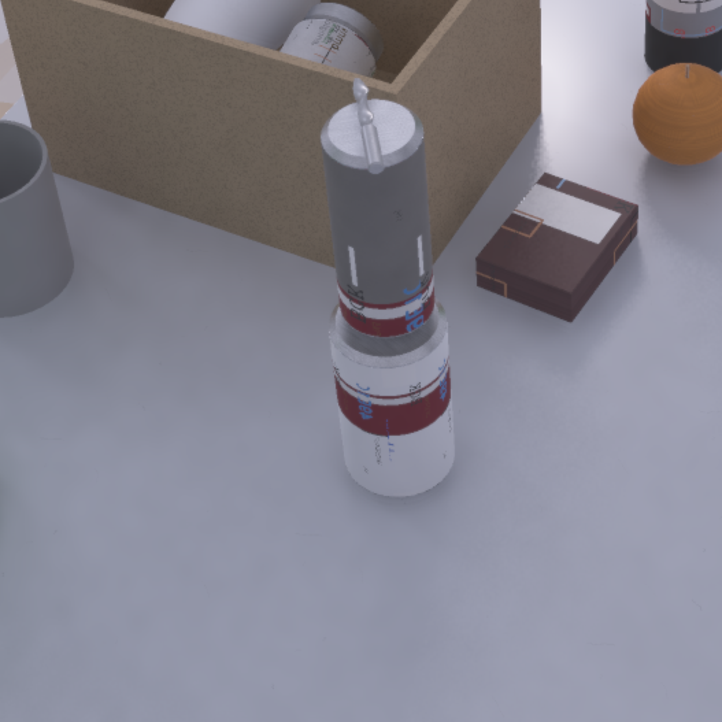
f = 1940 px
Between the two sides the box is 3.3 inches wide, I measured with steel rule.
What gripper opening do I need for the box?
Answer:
3.3 inches
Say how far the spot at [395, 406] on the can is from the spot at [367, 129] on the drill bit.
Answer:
8.1 inches
